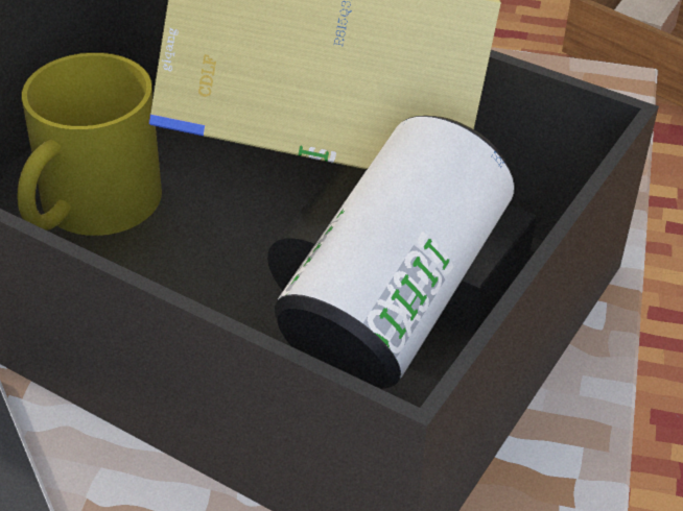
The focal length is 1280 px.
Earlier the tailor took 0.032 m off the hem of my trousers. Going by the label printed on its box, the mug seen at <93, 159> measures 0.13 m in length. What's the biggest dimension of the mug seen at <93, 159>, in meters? 0.13 m
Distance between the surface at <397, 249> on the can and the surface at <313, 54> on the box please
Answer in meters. approx. 0.158 m
